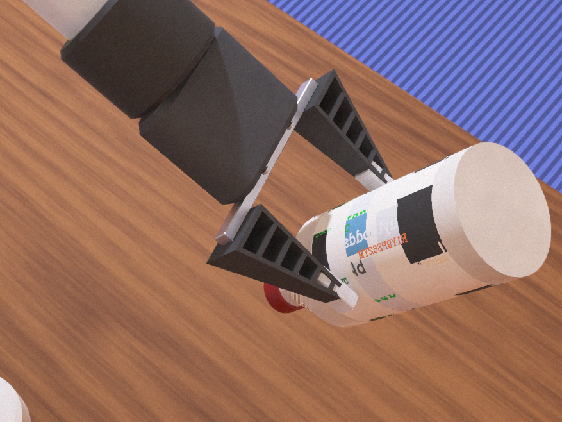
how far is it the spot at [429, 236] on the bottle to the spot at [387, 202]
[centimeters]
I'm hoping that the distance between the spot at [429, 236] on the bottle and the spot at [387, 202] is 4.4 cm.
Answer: 3.7
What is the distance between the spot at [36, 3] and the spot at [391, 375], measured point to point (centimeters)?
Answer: 41.3
